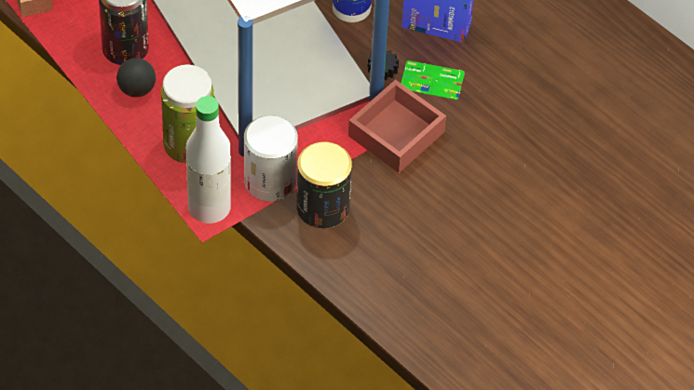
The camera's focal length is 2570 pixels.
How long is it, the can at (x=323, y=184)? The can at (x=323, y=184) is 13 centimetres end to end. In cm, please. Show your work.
True size = 13.0 cm, as given
So the length is 13.0 cm.
